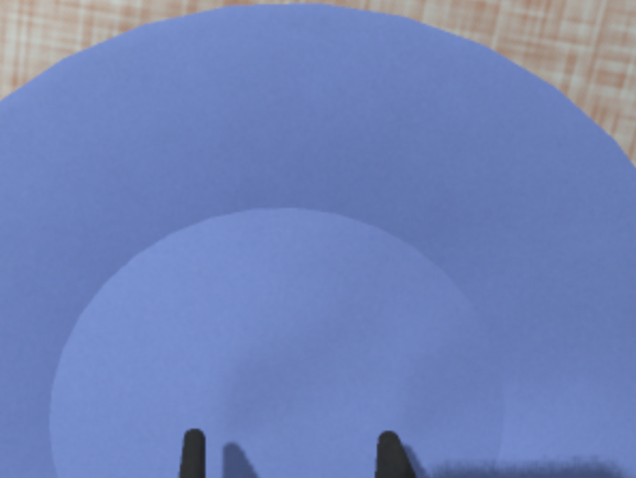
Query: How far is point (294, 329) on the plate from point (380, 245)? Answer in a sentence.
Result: The straight-line distance between point (294, 329) on the plate and point (380, 245) is 2.6 cm.
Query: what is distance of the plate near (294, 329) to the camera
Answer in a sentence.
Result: Measured from the camera, the plate near (294, 329) is 15.8 cm away.
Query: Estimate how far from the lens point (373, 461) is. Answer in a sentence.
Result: The distance between the lens and point (373, 461) is 16.7 cm.
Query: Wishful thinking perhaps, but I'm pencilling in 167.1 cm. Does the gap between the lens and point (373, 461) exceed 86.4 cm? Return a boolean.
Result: False
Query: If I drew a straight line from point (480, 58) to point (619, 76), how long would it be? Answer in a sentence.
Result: The direct distance between point (480, 58) and point (619, 76) works out to 4 cm.
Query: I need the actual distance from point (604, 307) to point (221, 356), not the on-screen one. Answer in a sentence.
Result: The 3D distance between point (604, 307) and point (221, 356) comes to 8.2 cm.
